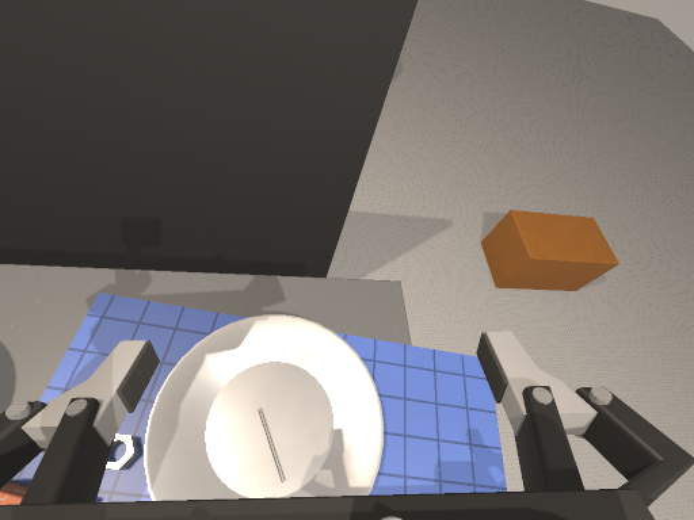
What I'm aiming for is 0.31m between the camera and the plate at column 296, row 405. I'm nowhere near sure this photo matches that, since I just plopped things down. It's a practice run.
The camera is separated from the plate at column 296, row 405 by 0.36m.
